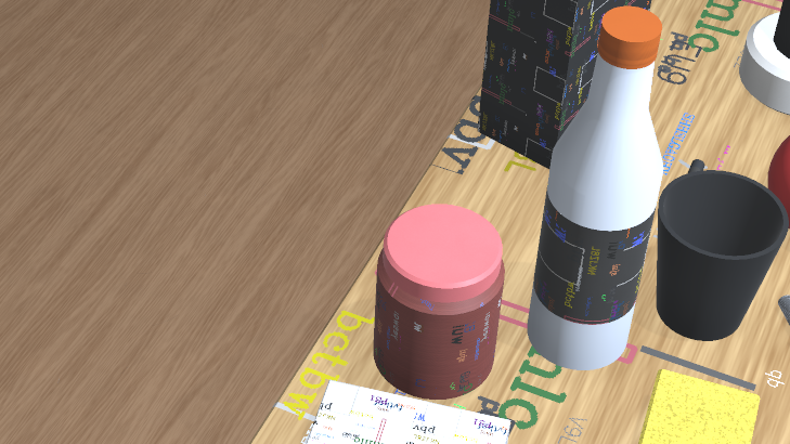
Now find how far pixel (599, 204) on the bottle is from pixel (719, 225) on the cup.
It's about 15 cm.
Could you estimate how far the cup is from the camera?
Roughly 95.7 cm from the viewpoint.
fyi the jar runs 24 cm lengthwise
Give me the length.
24 cm end to end.
